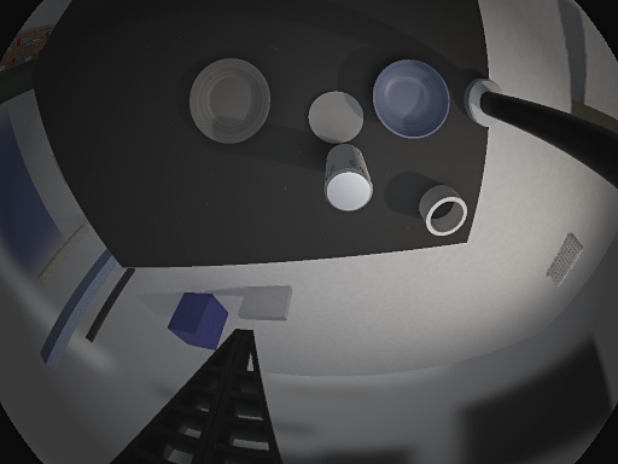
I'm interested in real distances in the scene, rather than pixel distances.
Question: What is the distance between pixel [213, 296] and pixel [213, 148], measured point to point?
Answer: 2.068 metres.

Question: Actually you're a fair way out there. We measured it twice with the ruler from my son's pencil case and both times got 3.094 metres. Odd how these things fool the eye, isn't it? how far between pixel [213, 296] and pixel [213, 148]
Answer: 3.094 metres.

